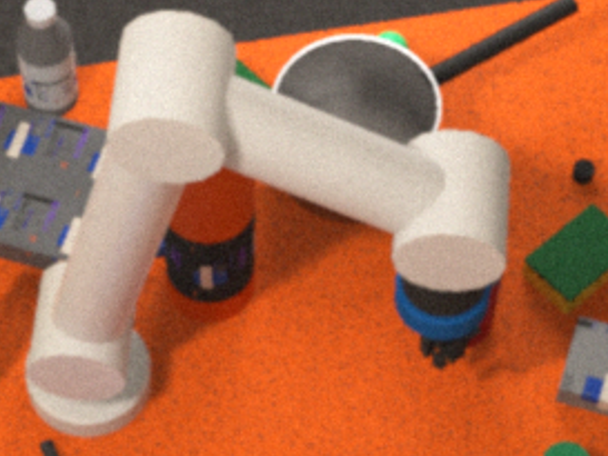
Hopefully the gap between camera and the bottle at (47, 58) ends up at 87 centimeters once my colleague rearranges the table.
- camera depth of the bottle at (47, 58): 225 centimeters
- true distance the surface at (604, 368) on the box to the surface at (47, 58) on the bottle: 63 centimeters
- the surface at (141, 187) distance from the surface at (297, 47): 63 centimeters
